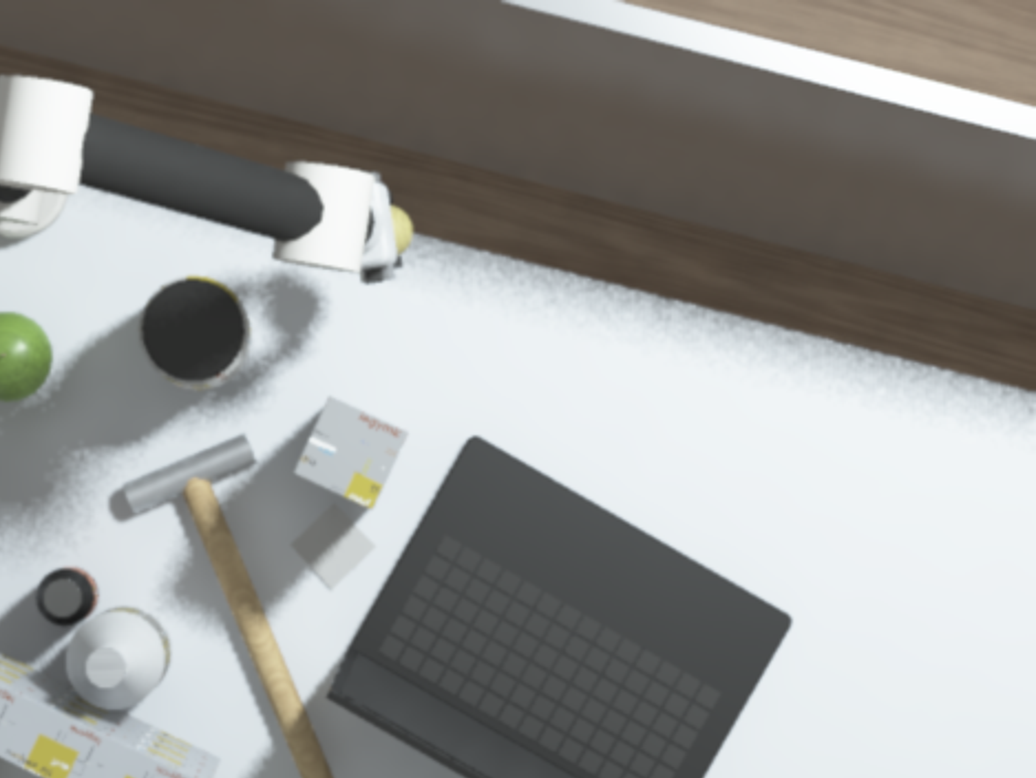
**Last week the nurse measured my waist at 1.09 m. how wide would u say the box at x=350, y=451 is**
Approx. 0.07 m.

